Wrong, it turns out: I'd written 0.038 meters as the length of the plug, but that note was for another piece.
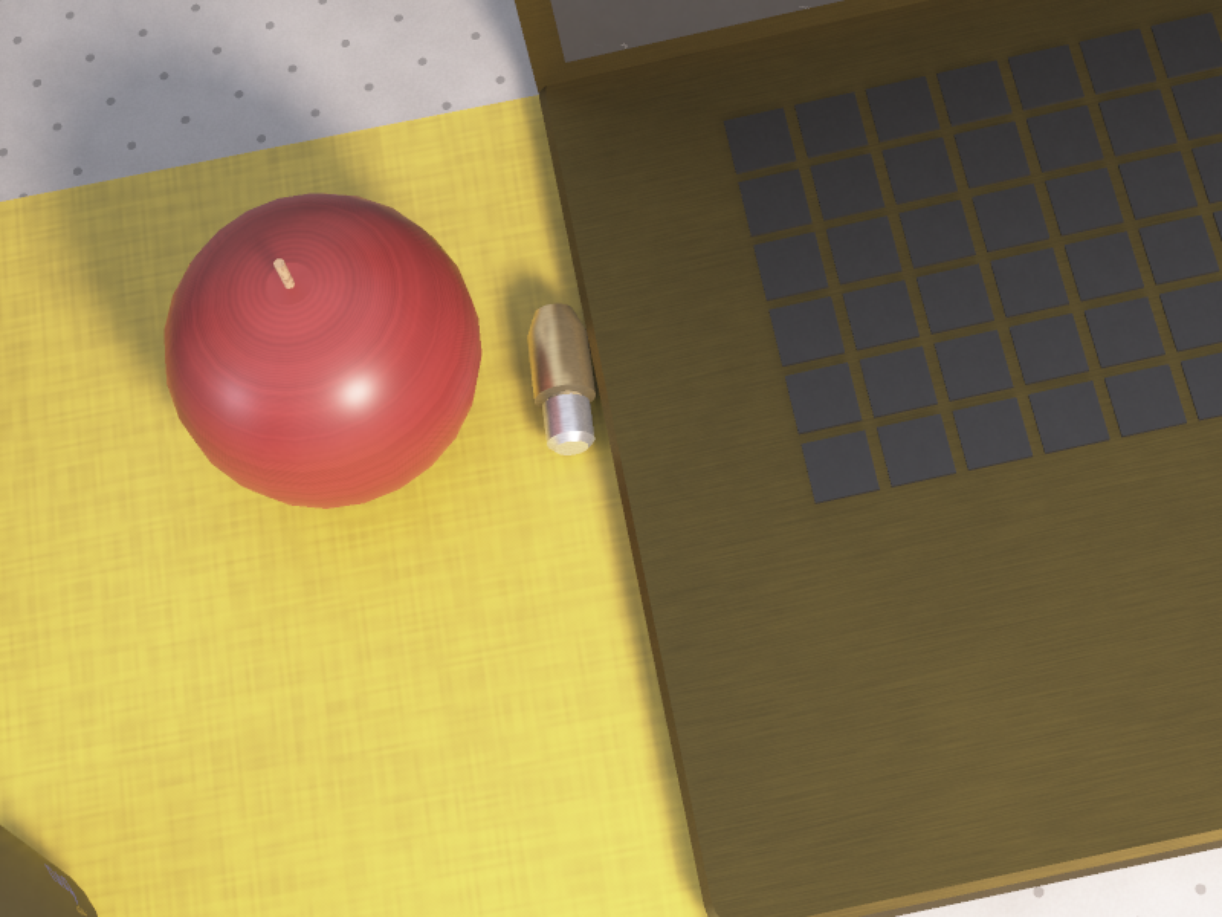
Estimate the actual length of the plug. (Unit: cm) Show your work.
Distance from the camera ≈ 61.2 cm
Opposite edges: (552, 304), (572, 454)
Apparent size = √((572 - 552)² + (454 - 304)²) = 151 px
Focal length ≈ 2420 px
Real size = distance from the camera × apparent size / focal length = 61.2 × 151 / 2420 = 3.8 cm
